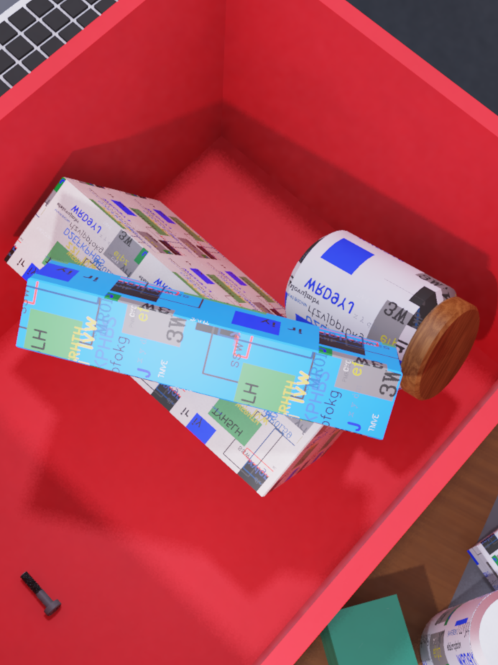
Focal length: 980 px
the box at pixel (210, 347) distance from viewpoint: 49.7 centimeters
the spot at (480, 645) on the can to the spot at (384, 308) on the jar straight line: 19.5 centimeters
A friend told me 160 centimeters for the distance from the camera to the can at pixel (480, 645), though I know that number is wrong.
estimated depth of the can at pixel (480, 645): 51.3 centimeters
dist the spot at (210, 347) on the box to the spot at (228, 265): 18.9 centimeters
